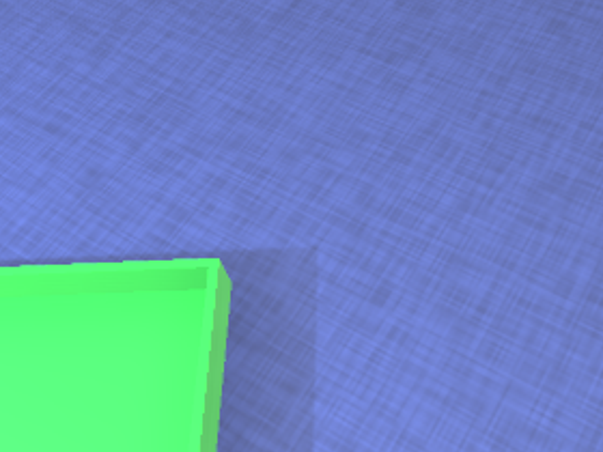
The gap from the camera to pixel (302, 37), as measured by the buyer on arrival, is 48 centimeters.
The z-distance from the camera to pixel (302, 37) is 48 centimeters.
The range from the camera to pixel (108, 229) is 41.5 centimeters.
